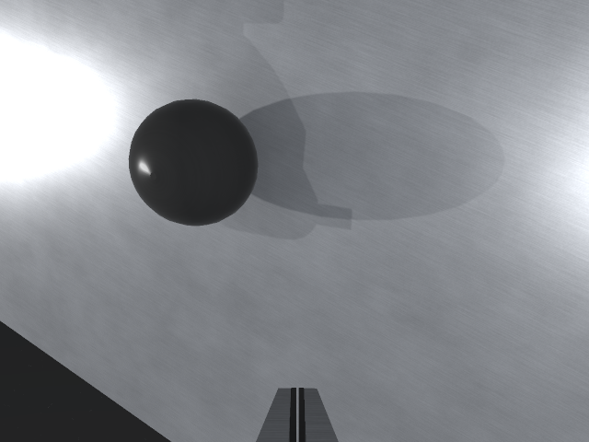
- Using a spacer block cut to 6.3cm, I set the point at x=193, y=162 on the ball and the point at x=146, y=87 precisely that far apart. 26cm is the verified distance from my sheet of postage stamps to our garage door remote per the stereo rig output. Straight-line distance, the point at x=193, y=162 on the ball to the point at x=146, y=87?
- Straight line: 6.3cm.
